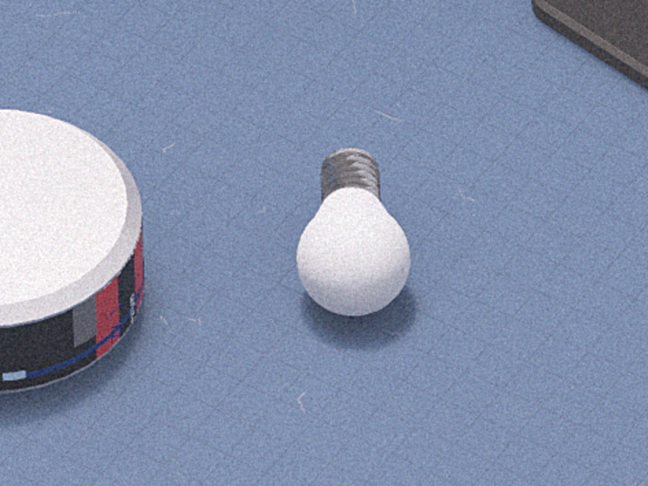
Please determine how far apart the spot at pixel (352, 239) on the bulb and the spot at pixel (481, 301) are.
5 centimetres
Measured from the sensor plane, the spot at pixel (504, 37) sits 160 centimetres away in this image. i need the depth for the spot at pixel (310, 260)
151 centimetres
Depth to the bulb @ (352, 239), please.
150 centimetres
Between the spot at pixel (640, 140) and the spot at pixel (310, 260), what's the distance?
12 centimetres
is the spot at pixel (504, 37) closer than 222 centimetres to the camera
Yes
